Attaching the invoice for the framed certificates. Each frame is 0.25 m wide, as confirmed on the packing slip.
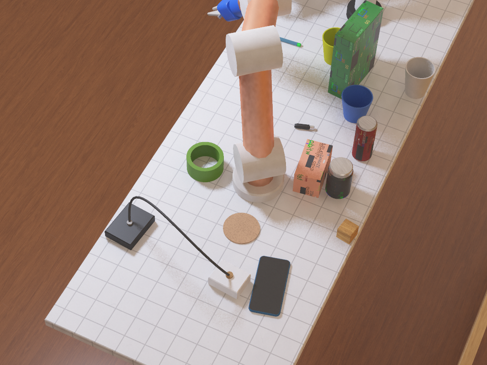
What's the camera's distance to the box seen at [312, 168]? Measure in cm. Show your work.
Real size ≈ 14.0 cm
Endpoints: (304, 193), (320, 142)
Size in the image = √((320 − 304)² + (193 − 142)²) = 53 px
Focal length ≈ 1060 px
Depth = focal length × real size ÷ size in the image = 1060 × 14.0 ÷ 53 = 280.0 cm
